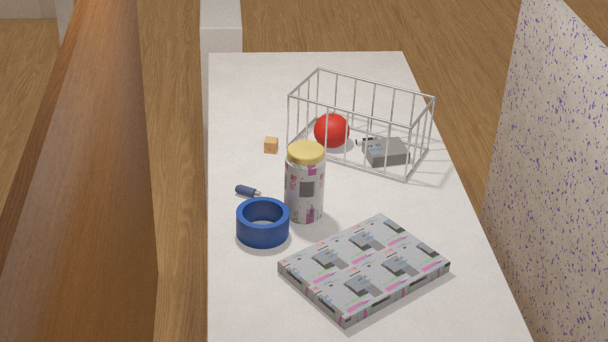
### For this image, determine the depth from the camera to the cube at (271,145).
Along the camera's viewing axis, the cube at (271,145) is 1.77 m out.

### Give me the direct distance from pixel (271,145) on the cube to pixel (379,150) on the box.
The Euclidean distance from pixel (271,145) on the cube to pixel (379,150) on the box measures 0.23 m.

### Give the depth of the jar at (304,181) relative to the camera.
Measured from the camera, the jar at (304,181) is 1.51 m away.

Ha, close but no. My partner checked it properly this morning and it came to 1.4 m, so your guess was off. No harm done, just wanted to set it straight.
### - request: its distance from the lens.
In camera coordinates, the jar at (304,181) has a depth of 1.4 m.

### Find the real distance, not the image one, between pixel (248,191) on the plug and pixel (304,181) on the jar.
The straight-line distance between pixel (248,191) on the plug and pixel (304,181) on the jar is 0.15 m.

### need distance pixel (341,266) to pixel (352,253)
Between pixel (341,266) and pixel (352,253), the distance is 0.04 m.

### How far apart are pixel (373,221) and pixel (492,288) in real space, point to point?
Between pixel (373,221) and pixel (492,288), the distance is 0.24 m.

